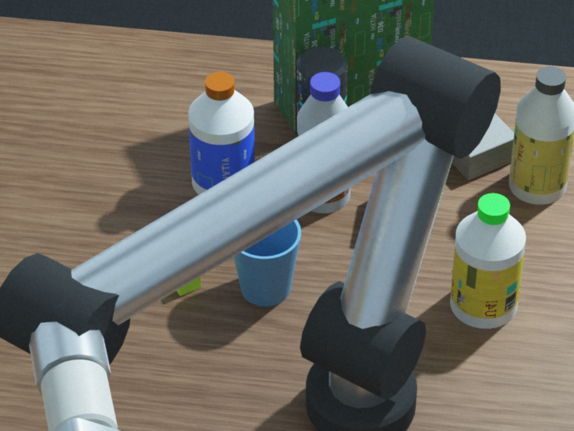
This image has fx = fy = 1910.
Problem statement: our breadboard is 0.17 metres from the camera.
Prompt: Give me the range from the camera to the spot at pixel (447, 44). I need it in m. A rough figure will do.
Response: 3.3

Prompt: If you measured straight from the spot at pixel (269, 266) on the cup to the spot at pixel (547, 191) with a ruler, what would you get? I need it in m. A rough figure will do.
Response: 0.3

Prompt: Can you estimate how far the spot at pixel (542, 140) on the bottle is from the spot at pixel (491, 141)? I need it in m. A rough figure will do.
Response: 0.1

